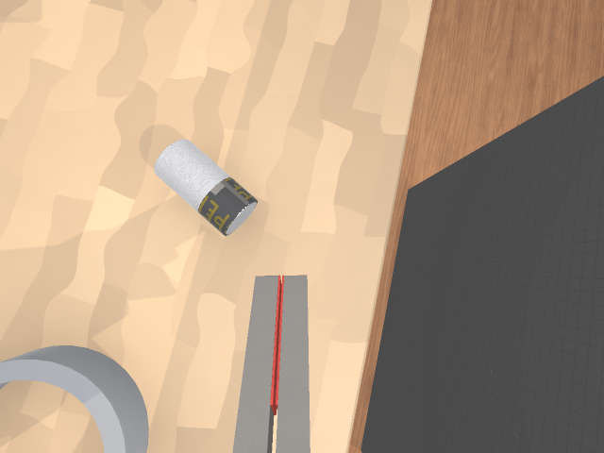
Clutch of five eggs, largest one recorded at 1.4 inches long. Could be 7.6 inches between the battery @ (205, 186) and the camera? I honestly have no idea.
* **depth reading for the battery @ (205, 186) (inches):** 5.9
